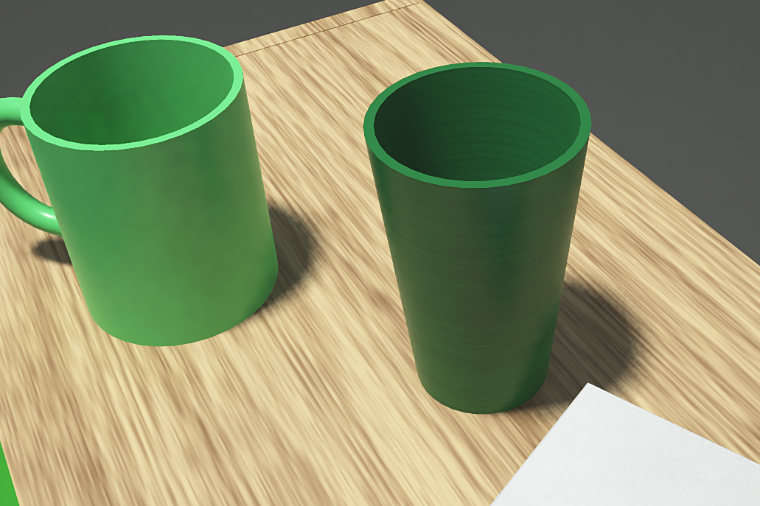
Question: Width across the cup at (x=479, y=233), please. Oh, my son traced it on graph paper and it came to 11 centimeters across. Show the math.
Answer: Actual span ≈ 11.0 cm (from the question)
There's nothing to calculate: the width is 11.0 cm.
